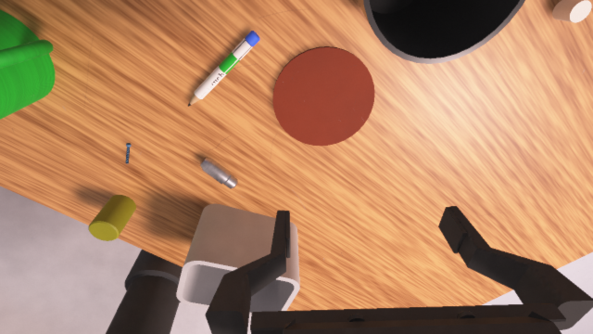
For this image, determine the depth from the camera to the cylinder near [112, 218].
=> 31.5 centimetres
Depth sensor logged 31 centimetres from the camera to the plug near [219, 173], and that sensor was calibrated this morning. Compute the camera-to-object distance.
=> 31 centimetres
